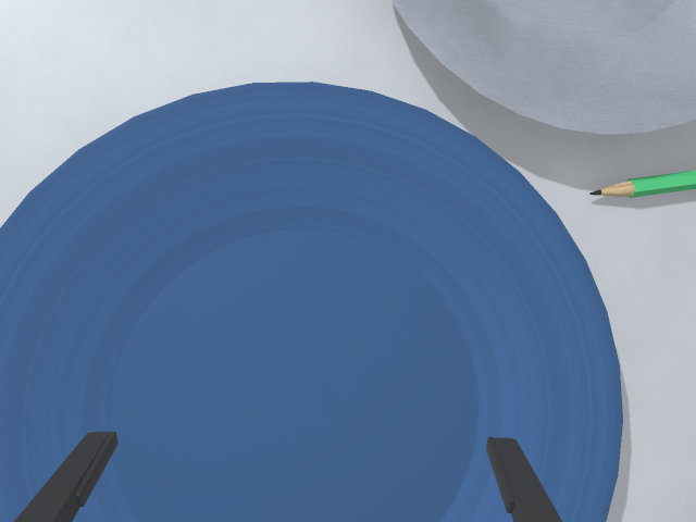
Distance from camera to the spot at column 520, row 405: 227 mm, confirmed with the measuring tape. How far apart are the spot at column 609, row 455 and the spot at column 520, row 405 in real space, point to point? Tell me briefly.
39 mm
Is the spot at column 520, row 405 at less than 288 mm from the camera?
Yes.
